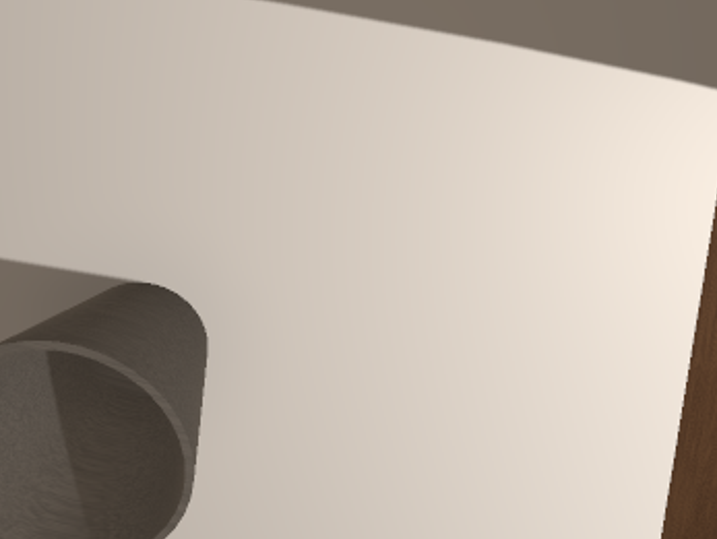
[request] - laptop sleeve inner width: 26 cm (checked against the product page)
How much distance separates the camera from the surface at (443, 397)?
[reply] It's roughly 29.2 cm from the lens.
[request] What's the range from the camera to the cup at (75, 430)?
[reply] The cup at (75, 430) sits about 24 cm away.
